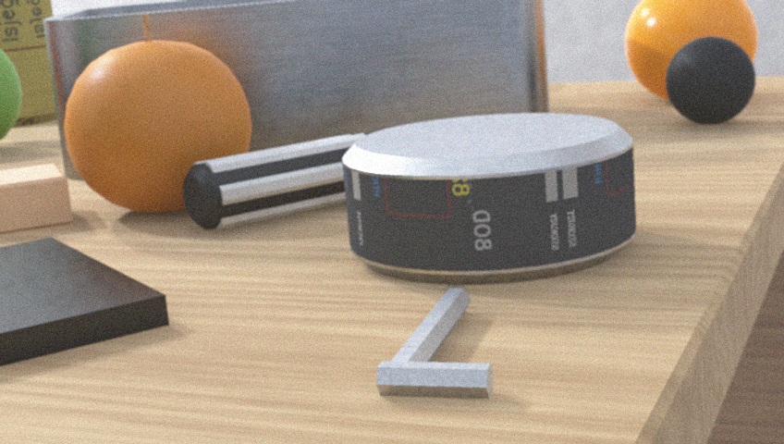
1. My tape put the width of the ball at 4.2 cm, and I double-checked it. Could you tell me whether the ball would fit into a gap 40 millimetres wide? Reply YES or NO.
NO
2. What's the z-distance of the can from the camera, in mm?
347 millimetres
